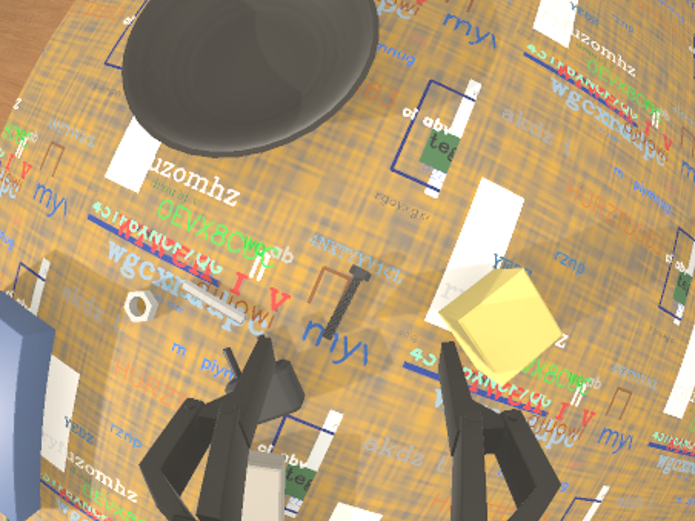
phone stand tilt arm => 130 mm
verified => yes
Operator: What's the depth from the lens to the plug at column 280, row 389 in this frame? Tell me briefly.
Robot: Approximately 171 mm.
